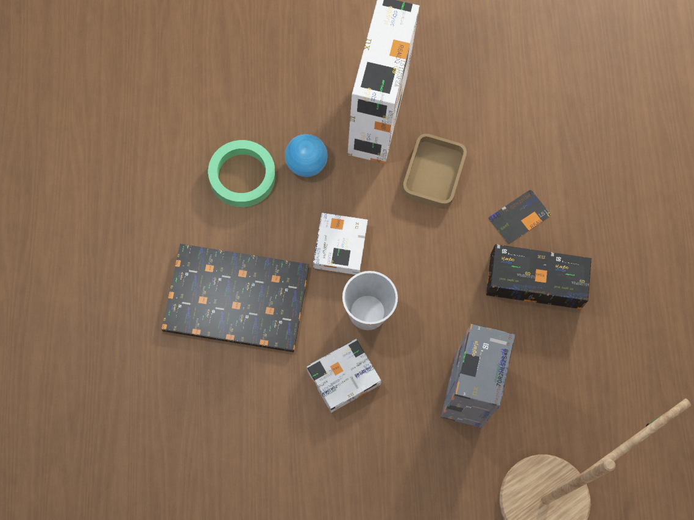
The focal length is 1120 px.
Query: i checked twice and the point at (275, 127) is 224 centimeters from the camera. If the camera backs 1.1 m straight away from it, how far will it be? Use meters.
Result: That comes to 3.34 m.
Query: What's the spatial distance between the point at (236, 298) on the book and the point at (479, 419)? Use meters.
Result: It comes to 0.51 m.
